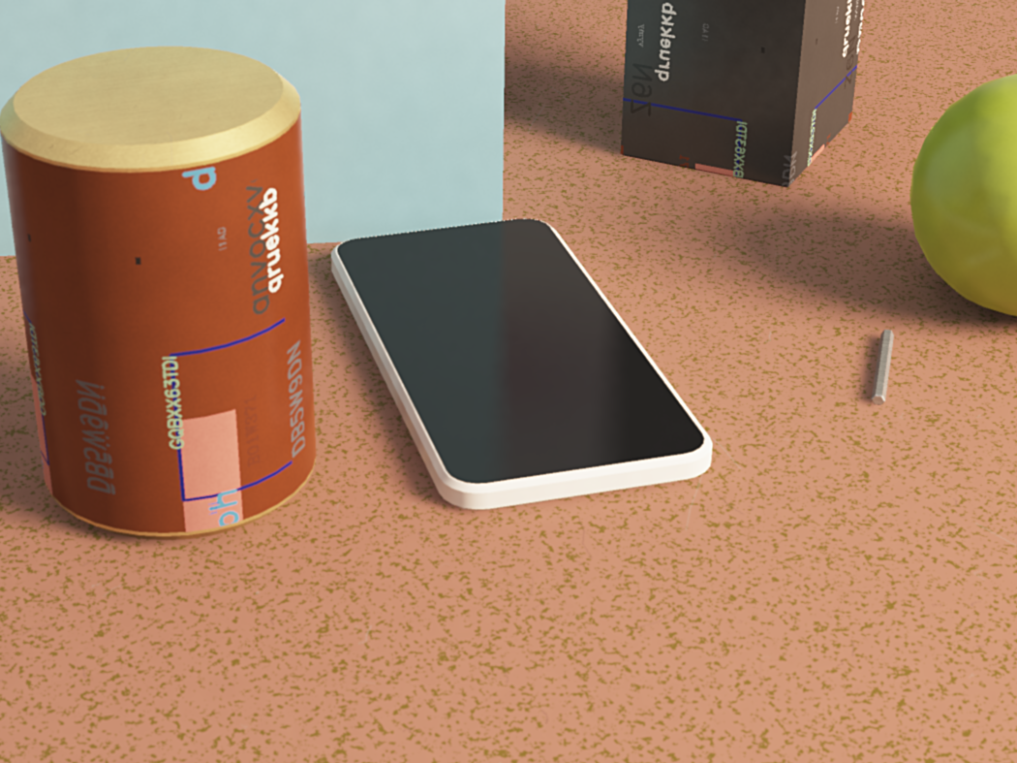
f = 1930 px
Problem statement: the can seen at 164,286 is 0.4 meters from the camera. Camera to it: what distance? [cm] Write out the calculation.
Depth ≈ 40.0 cm (your figure)
Answer: 40.0 cm
